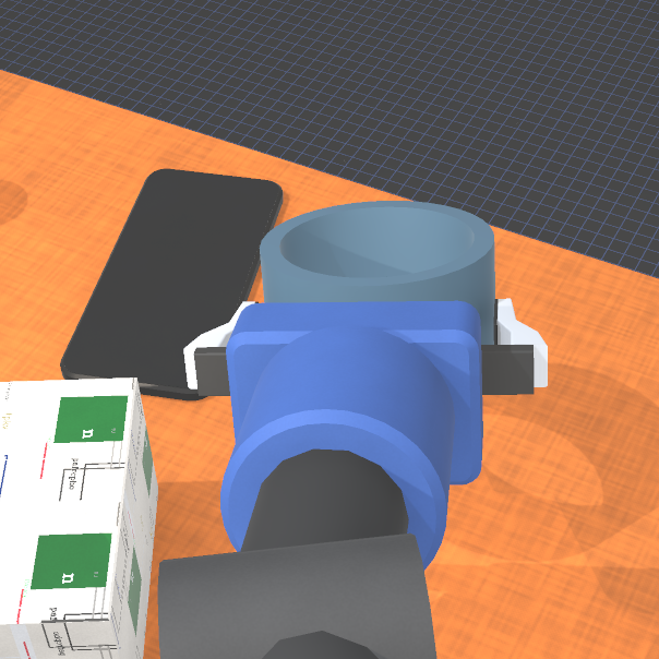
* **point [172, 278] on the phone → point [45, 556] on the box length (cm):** 23
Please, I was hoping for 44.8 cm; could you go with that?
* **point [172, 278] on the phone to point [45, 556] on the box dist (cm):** 23
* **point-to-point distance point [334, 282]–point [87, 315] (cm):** 22.7
